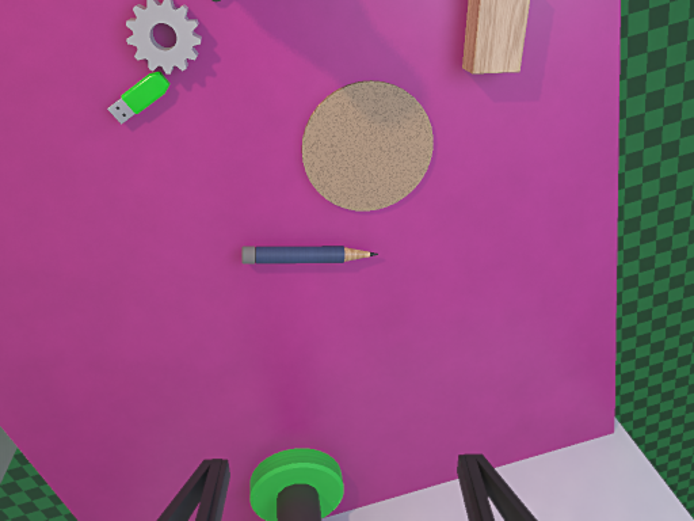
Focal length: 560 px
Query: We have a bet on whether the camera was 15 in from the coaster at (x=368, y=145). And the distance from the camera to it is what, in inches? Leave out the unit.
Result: 15.1
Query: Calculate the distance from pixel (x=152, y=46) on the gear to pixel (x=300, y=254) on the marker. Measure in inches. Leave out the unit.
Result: 6.6
